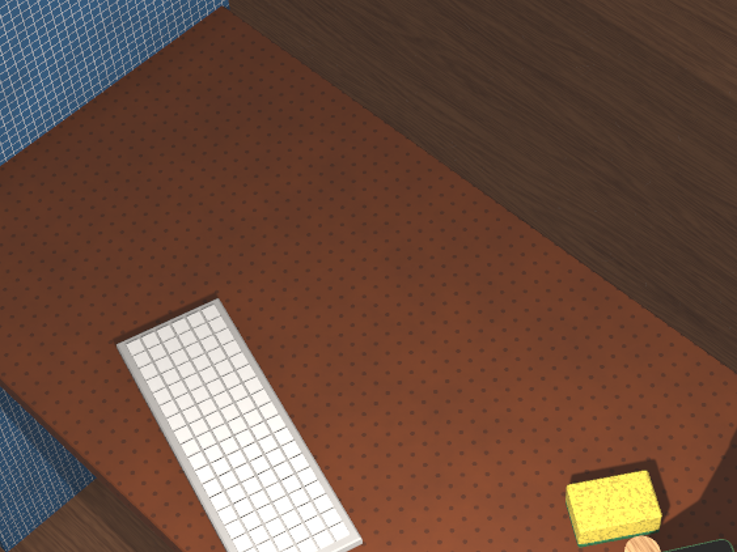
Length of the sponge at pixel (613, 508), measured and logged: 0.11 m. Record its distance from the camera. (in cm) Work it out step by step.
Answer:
Actual size ≈ 11.0 cm (given)
Endpoints: (569, 516), (657, 500)
Size in pixels = sqrt((657 - 569)^2 + (516 - 500)^2) = 89 px
Focal length ≈ 1740 px
Depth = focal length * actual size / size in pixels = 1740 * 11.0 / 89 = 215.1 cm
